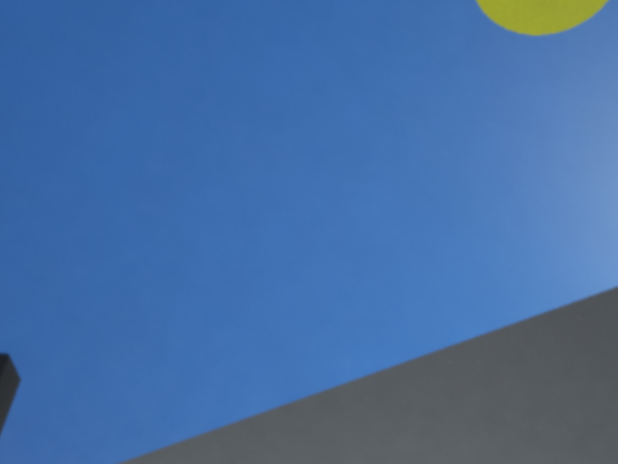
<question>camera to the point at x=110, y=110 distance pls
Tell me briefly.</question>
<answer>48.2 cm from the camera.</answer>
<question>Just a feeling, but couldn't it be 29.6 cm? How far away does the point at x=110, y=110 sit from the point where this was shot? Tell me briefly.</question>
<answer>48.2 cm from the camera.</answer>
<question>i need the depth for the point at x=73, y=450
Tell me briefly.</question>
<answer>77.9 cm or so.</answer>
